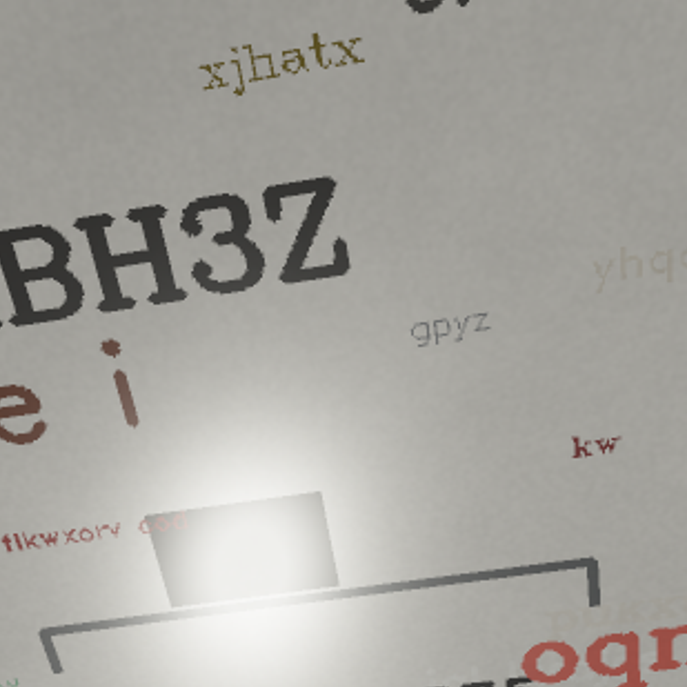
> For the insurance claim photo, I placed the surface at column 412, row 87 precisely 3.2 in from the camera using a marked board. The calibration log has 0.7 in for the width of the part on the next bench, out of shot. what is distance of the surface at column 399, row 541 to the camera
3.9 in.
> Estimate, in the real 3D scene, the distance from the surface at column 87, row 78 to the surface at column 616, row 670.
3.1 in.
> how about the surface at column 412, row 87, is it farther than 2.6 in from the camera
Yes.
